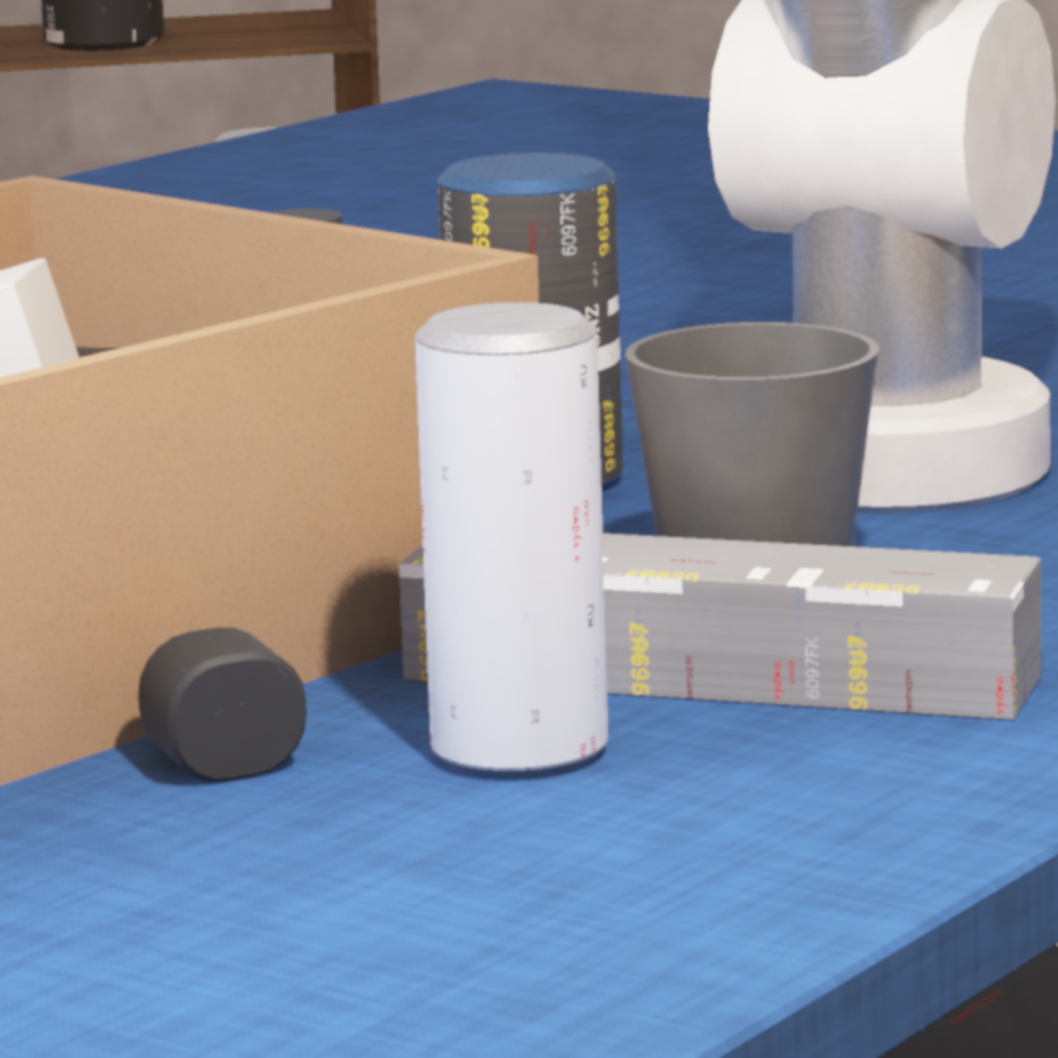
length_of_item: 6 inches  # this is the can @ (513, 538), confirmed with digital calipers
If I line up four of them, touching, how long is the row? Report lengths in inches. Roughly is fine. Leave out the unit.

24

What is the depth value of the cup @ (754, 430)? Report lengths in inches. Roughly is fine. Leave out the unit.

55

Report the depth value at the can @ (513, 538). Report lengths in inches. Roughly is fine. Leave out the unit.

49

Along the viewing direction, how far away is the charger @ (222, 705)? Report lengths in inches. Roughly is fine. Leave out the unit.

50

